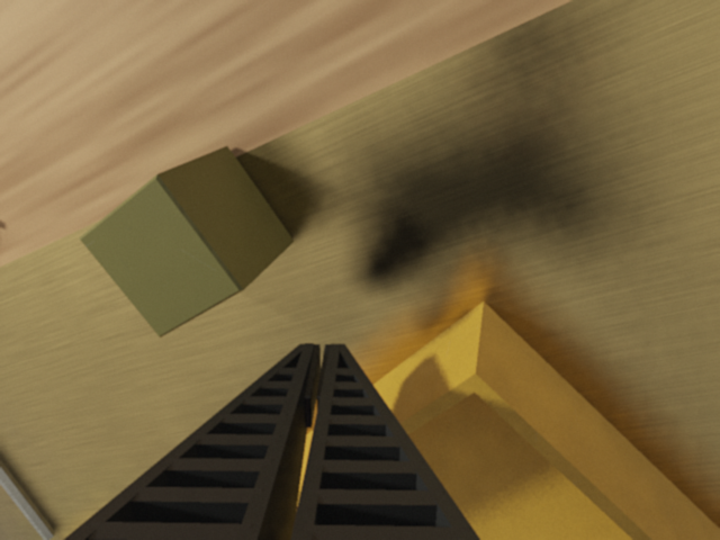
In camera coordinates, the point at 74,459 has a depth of 208 millimetres.
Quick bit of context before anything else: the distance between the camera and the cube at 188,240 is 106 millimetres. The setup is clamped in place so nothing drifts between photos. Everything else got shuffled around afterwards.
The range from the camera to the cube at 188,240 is 106 millimetres.
